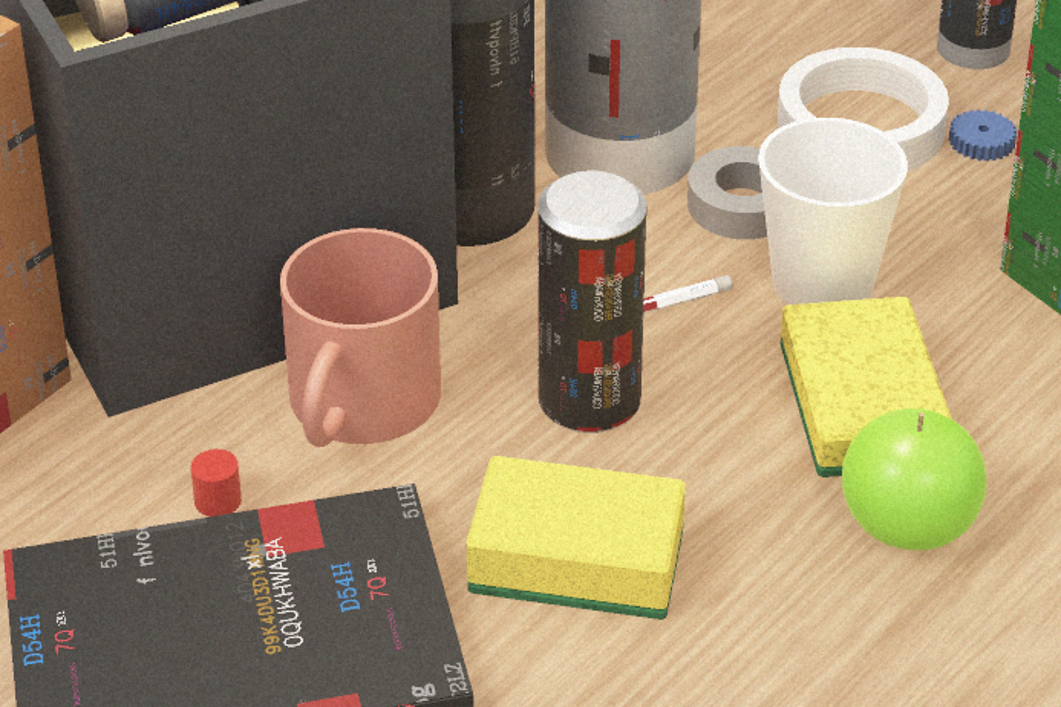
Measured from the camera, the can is 1230 millimeters away.
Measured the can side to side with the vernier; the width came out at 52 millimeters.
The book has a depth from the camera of 1148 millimeters.
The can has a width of 52 millimeters.
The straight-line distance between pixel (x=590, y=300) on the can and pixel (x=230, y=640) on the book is 236 millimeters.
